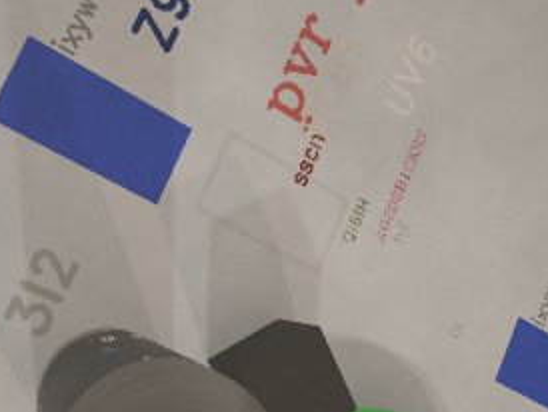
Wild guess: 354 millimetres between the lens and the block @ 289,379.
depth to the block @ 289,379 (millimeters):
258
